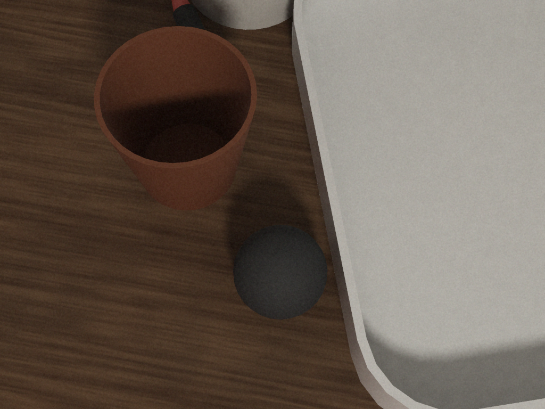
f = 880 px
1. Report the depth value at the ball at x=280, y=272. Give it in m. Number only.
0.462
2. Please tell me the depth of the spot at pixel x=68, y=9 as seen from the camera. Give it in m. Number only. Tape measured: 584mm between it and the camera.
0.584
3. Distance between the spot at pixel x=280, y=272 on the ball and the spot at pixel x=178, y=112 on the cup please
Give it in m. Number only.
0.134
